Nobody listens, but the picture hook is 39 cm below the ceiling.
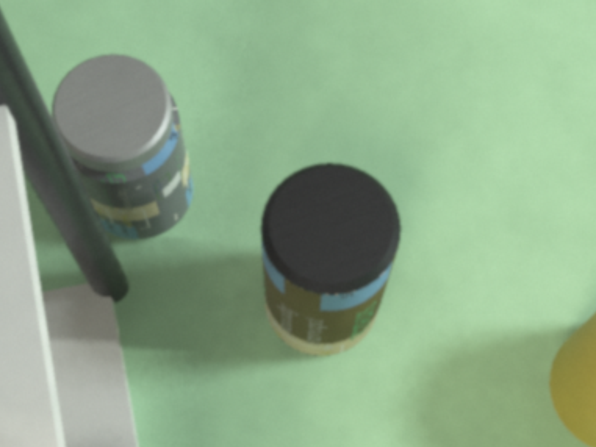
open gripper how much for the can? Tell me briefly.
The true width of the can is 6.1 cm.
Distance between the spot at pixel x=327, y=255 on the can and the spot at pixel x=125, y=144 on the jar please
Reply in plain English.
Straight-line distance, the spot at pixel x=327, y=255 on the can to the spot at pixel x=125, y=144 on the jar: 11.8 cm.
